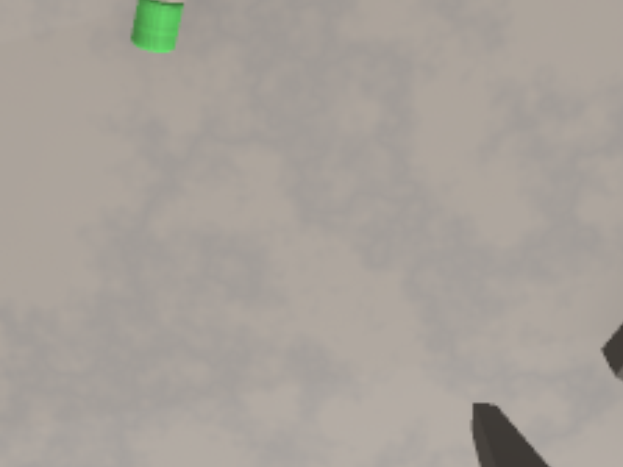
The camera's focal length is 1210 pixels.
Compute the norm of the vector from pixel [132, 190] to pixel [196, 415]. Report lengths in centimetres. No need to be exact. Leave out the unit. 7
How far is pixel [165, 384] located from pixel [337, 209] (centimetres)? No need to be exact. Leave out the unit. 7
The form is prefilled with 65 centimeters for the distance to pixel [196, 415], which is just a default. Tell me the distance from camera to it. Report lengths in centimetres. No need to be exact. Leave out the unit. 36
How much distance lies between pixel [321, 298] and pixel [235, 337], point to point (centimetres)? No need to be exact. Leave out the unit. 3
